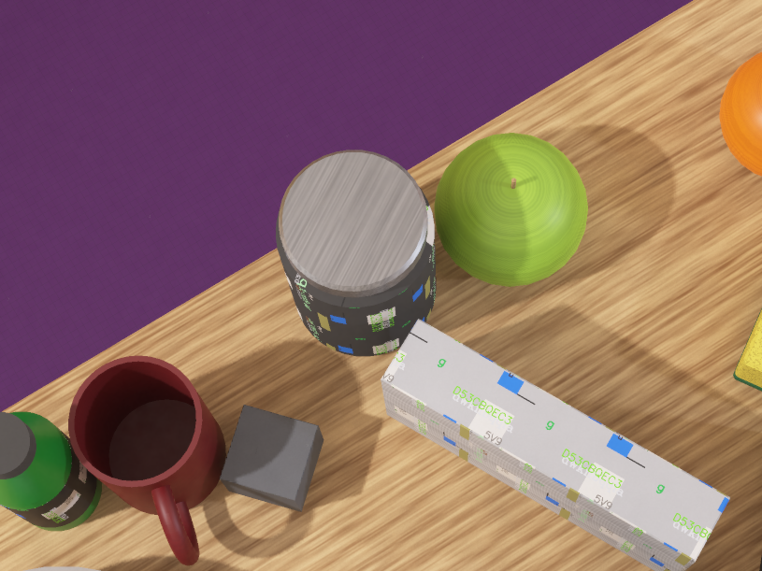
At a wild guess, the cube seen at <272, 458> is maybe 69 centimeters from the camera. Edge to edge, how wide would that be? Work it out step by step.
Depth ≈ 90.6 cm
Opposite edges: (230, 445), (313, 469)
Size in the image = √((313 − 230)² + (469 − 445)²) = 86 px
Focal length ≈ 1730 px
Physical size = depth × size in the image ÷ focal length = 90.6 × 86 ÷ 1730 = 4.5 cm
